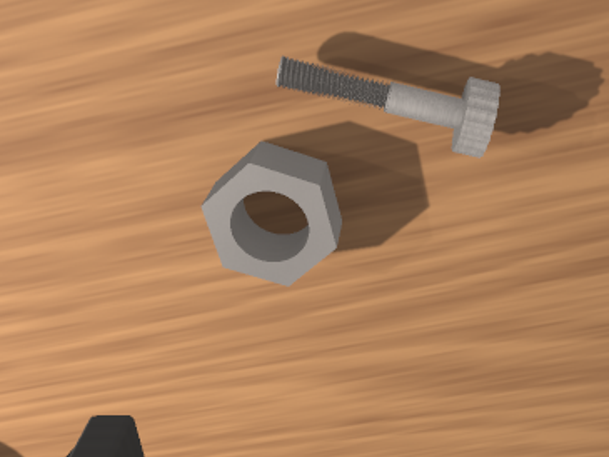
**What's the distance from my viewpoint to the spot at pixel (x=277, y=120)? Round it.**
22 centimetres

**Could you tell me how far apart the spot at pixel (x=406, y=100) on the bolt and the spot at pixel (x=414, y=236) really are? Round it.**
5 centimetres

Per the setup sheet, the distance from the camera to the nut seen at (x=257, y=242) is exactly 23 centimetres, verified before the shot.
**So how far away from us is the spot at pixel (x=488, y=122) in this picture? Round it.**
19 centimetres

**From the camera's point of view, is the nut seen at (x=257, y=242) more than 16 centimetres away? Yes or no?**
Yes

